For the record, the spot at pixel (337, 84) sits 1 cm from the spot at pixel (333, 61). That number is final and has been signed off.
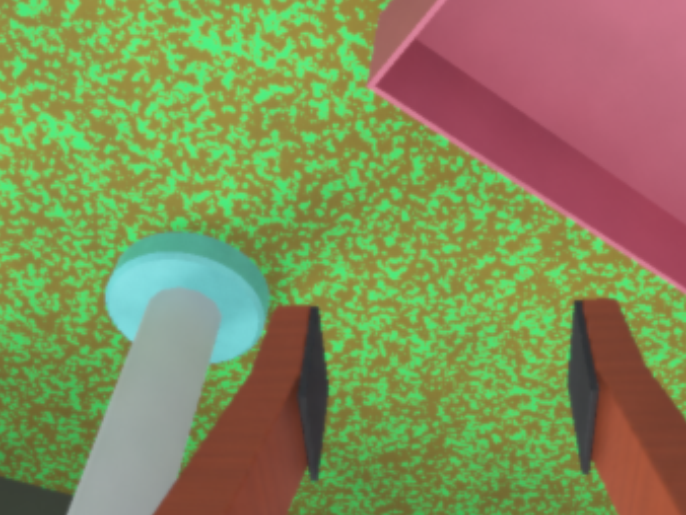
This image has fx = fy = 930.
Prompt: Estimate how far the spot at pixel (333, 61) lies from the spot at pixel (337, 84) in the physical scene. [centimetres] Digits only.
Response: 1

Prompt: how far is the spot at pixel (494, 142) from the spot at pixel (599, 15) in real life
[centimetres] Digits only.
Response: 6.2

